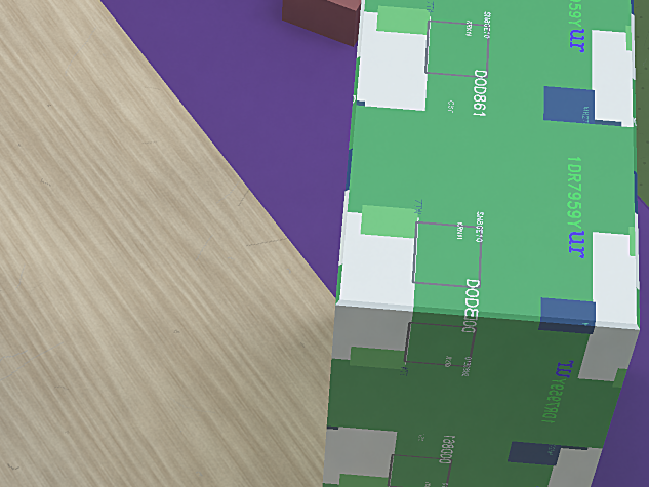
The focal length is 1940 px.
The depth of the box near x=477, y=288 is 39 cm.
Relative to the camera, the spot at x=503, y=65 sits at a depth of 43 cm.
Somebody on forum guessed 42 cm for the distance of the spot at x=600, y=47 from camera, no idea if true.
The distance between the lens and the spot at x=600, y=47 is 43 cm.
